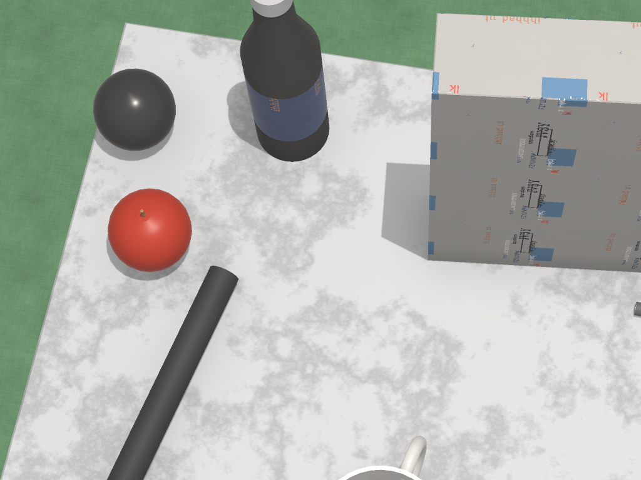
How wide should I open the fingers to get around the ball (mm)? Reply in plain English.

The true width of the ball is 65mm.

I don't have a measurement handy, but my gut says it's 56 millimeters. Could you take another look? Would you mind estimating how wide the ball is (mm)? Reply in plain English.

The width across the ball works out to 65mm.

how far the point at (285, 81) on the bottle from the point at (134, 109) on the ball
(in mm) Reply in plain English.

In the real scene, the point at (285, 81) on the bottle and the point at (134, 109) on the ball are separated by 149mm, point to point.

